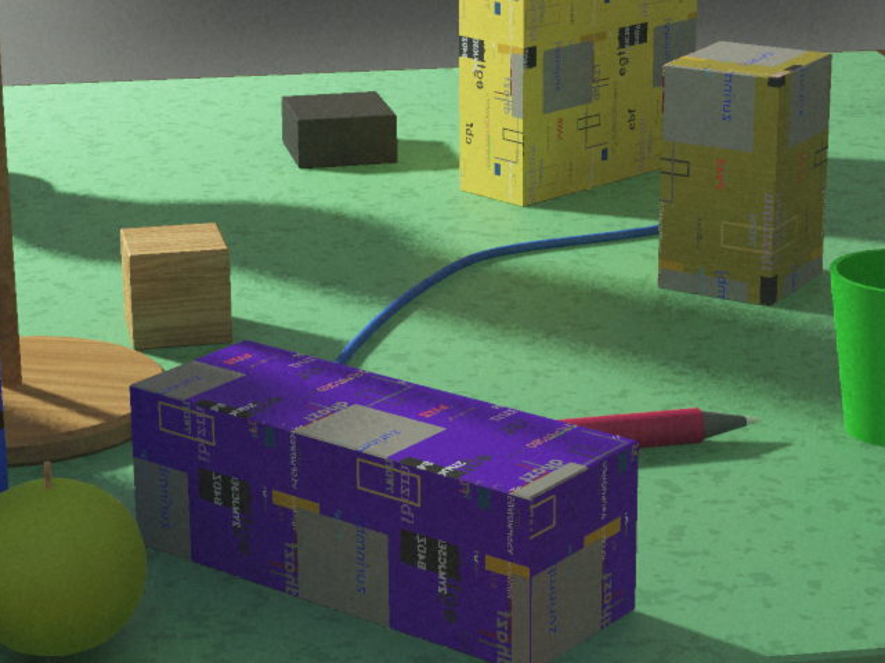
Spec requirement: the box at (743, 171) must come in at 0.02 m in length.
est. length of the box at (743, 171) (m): 0.14
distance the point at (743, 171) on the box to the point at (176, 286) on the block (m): 0.31
